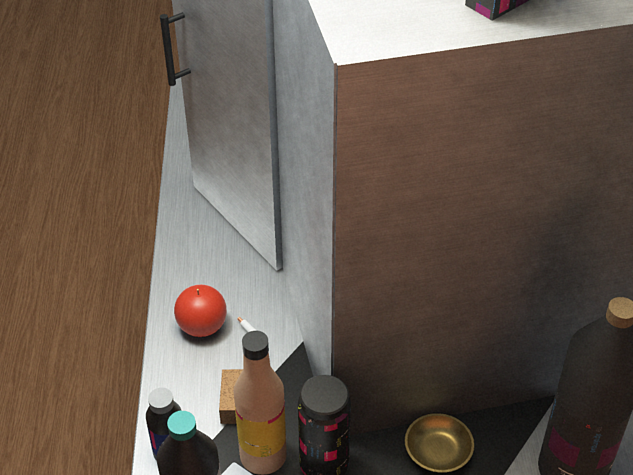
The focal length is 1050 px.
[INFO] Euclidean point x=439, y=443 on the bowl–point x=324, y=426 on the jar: 8 inches.
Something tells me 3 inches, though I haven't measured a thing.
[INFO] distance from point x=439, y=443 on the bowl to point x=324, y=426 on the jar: 8 inches.
